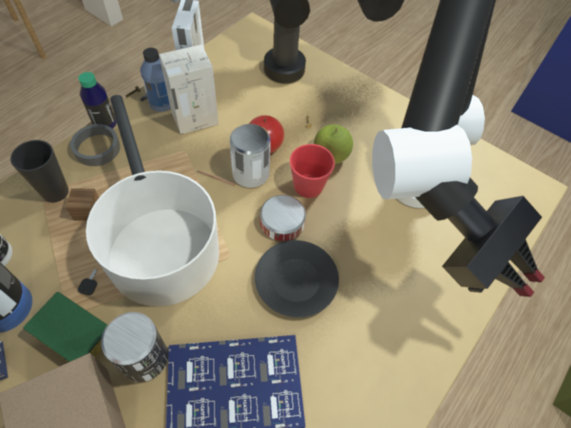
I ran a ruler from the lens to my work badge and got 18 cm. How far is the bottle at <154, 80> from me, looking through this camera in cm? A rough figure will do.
Approximately 95 cm.
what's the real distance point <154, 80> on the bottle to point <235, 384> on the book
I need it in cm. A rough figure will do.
Approximately 61 cm.
